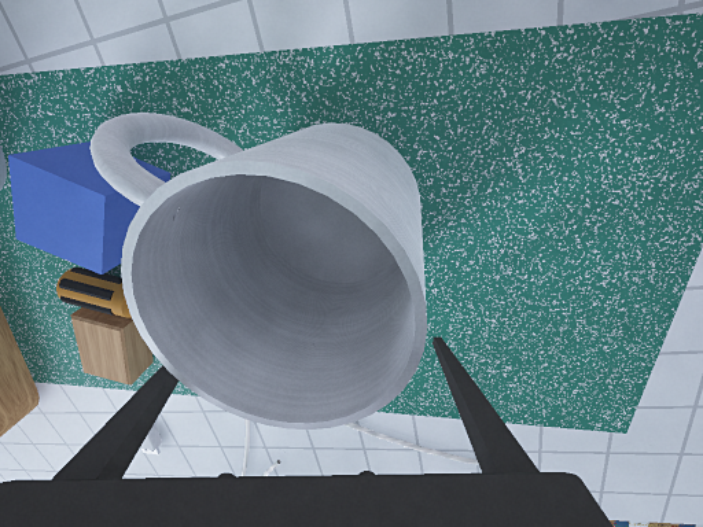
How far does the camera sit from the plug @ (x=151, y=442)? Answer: Approx. 0.283 m
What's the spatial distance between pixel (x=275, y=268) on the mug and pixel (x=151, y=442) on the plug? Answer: Approx. 0.211 m
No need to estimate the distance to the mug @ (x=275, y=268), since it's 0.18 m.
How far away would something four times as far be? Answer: 0.72 m
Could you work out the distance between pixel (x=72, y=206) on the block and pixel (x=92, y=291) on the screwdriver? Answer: Approx. 0.072 m
